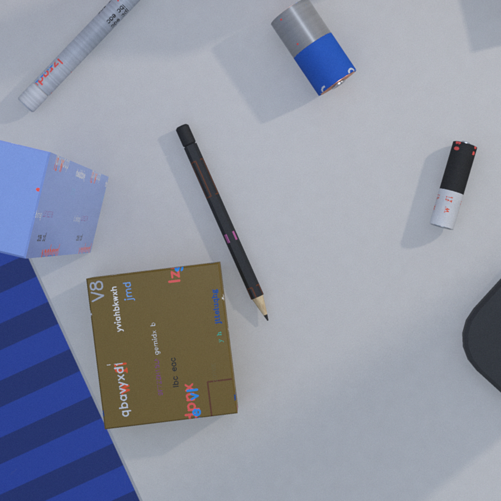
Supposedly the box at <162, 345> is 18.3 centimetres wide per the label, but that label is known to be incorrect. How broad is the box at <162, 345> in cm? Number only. 7.6
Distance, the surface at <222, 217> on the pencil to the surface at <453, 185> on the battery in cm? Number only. 13.4
